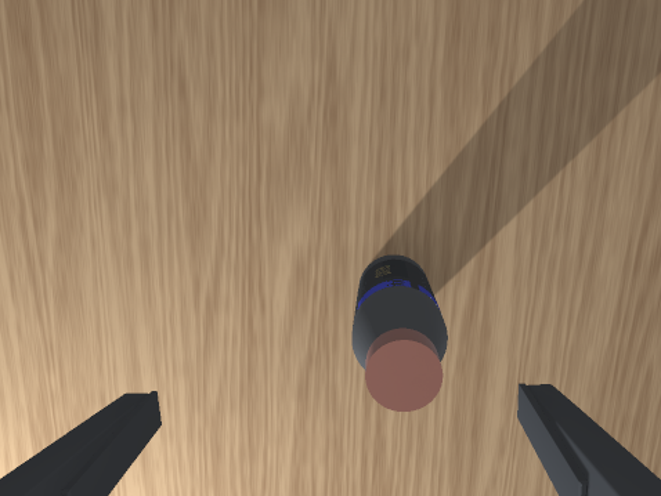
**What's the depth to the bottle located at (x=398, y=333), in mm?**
approximately 193 millimeters

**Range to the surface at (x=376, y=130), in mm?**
approximately 297 millimeters

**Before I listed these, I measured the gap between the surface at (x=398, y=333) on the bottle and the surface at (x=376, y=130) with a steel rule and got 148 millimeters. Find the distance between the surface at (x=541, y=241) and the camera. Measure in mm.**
approximately 301 millimeters

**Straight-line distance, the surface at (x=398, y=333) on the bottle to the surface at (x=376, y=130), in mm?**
148 millimeters

